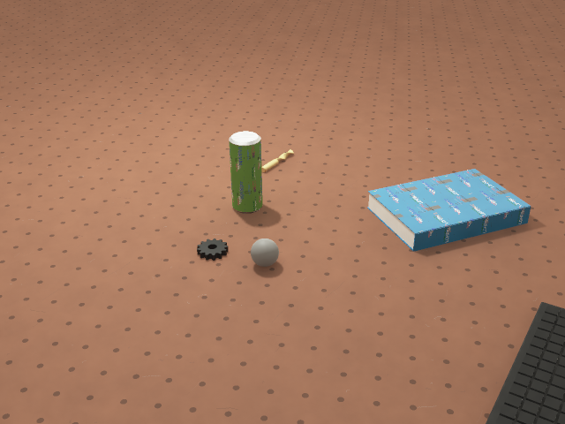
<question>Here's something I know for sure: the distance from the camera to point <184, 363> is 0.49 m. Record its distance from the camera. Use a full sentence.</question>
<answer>The scene depth at point <184, 363> is 0.49 m.</answer>
